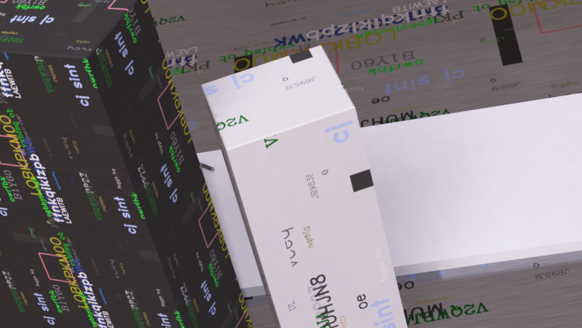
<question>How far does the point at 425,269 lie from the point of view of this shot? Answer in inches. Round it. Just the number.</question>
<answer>37</answer>
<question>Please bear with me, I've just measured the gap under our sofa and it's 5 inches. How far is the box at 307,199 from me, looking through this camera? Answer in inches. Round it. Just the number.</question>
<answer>32</answer>
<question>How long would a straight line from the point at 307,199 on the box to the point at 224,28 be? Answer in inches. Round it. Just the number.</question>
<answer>18</answer>
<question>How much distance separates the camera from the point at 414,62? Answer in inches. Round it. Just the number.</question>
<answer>45</answer>
